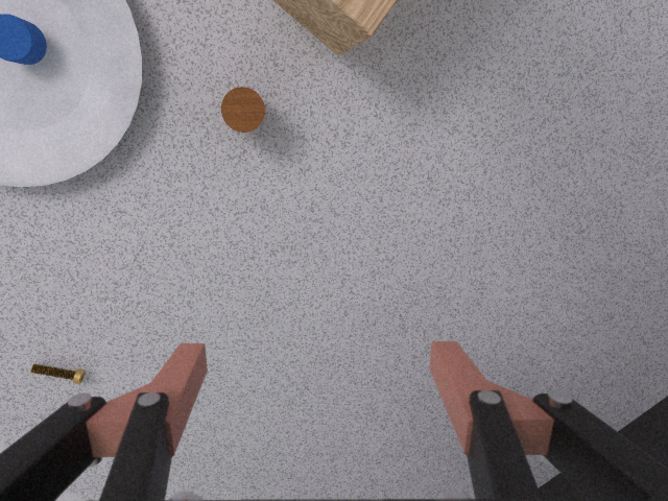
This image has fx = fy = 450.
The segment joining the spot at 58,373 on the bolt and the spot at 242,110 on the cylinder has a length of 26.4 cm.
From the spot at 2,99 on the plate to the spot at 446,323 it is 39.6 cm.
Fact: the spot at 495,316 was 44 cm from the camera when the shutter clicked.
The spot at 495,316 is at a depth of 44 cm.
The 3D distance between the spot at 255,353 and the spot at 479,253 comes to 22.2 cm.
